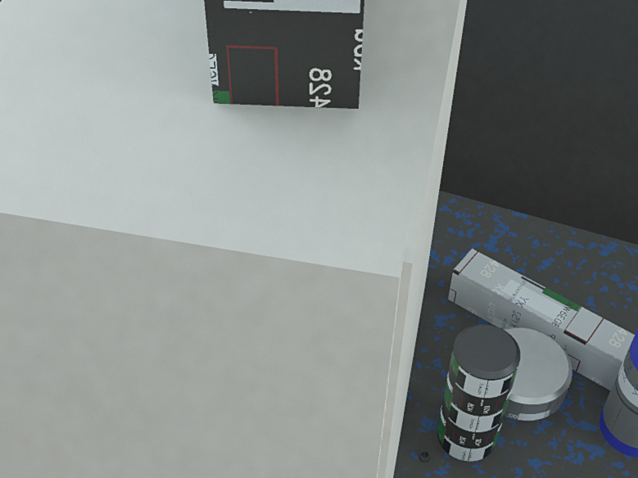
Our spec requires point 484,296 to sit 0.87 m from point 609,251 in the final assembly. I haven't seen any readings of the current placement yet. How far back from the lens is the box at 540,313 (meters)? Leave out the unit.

0.858

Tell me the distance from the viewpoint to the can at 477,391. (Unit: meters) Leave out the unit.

0.723

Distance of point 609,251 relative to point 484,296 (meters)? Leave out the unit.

0.178

